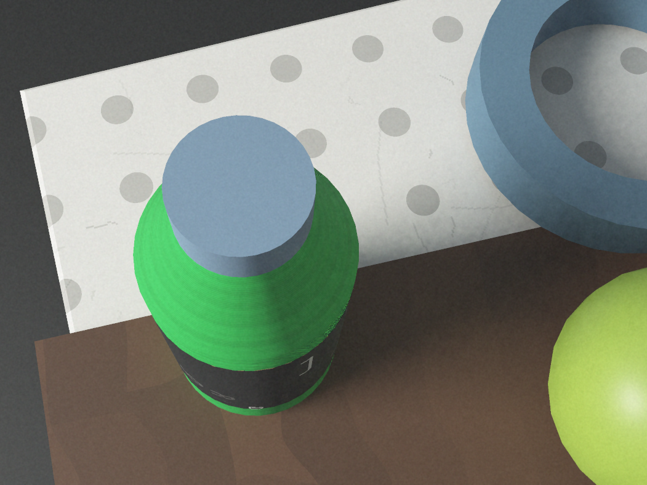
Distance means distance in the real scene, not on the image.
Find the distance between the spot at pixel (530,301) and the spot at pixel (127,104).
about 16.1cm

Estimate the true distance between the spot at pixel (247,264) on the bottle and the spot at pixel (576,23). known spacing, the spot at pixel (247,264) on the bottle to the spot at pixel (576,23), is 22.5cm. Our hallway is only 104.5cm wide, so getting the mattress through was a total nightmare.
22.5cm

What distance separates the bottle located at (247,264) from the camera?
about 17.3cm

